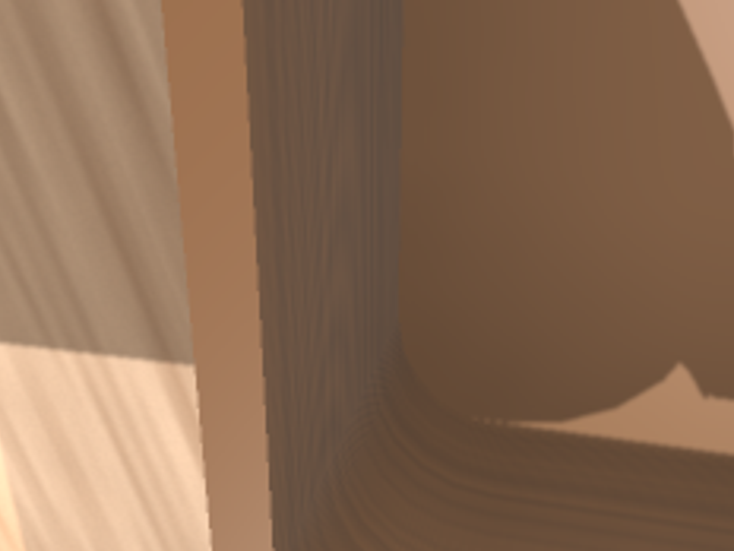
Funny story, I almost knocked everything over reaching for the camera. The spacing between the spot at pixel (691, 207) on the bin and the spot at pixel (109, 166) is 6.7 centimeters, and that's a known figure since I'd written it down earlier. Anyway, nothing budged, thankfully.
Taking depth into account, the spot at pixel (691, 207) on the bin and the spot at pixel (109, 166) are 6.7 centimeters apart.
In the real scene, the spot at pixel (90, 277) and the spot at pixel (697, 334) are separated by 7.4 centimeters, point to point.
